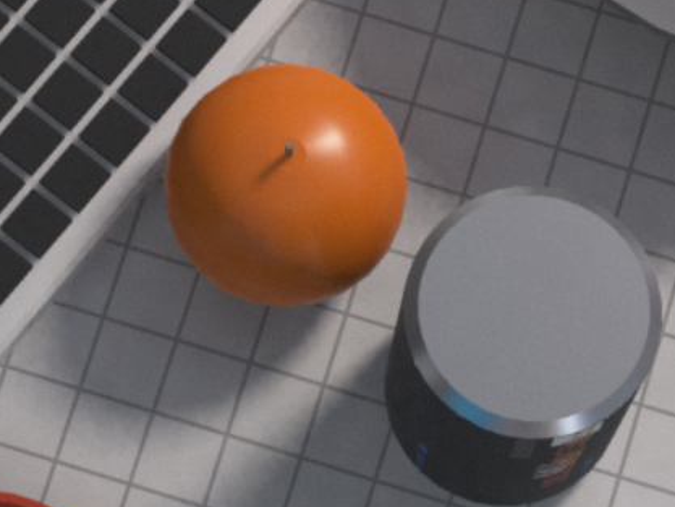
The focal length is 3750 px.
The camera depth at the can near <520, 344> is 1061 millimeters.
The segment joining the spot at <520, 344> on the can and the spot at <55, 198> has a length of 179 millimeters.
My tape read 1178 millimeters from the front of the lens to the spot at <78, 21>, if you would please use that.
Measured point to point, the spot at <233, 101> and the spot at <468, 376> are 126 millimeters apart.
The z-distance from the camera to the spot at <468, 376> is 1058 millimeters.
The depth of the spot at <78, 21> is 1178 millimeters.
